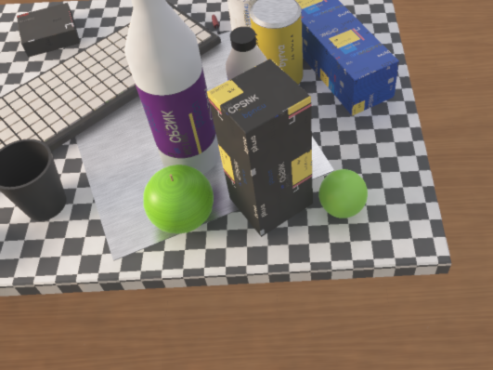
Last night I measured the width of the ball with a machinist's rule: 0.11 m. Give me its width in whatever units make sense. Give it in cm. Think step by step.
Actual span = 11.0 cm (given)
So the width is 11.0 cm.
